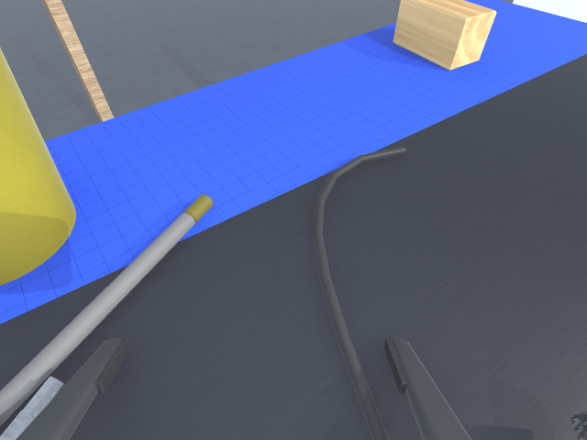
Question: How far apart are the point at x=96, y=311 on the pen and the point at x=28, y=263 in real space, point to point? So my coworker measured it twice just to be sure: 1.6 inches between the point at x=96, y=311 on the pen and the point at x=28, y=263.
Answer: 1.6 inches

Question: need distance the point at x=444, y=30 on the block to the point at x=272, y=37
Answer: 81.1 inches

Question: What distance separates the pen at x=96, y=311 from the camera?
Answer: 4.5 inches

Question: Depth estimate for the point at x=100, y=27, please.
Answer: 86.2 inches

